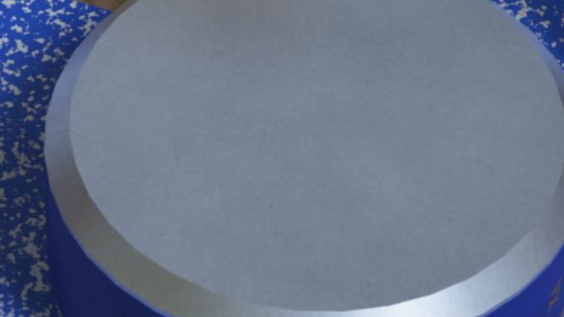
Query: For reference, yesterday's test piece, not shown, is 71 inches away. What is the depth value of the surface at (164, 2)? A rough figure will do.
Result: The distance from the camera to the surface at (164, 2) is 20 inches.
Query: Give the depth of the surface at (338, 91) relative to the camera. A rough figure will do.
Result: The distance between the lens and the surface at (338, 91) is 19 inches.
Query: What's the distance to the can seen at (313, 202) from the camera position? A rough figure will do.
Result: The depth of the can seen at (313, 202) is 19 inches.
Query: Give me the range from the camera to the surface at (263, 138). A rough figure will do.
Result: Measured from the camera, the surface at (263, 138) is 19 inches away.
